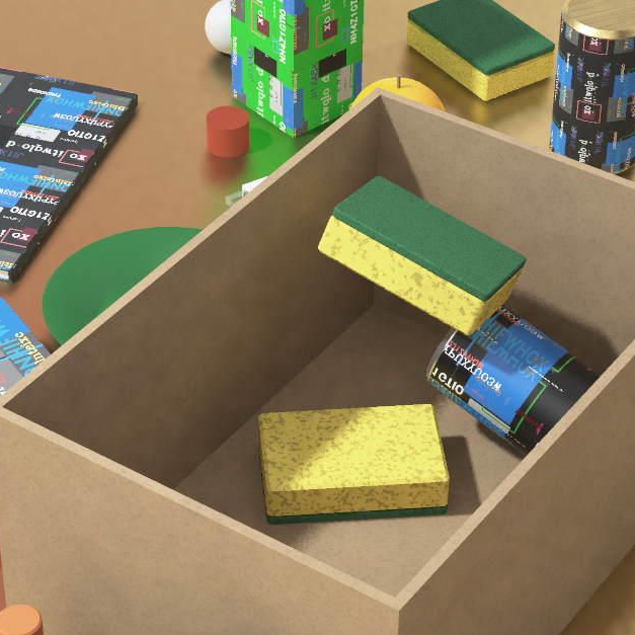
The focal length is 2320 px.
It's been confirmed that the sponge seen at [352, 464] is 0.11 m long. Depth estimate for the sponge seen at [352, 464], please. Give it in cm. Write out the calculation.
True size ≈ 11.0 cm (as stated)
Edges: (260, 469), (444, 458)
Apparent size = sqrt((444 - 260)^2 + (469 - 458)^2) = 184 px
Distance = focal length * true size / apparent size = 2320 * 11.0 / 184 = 138.7 cm
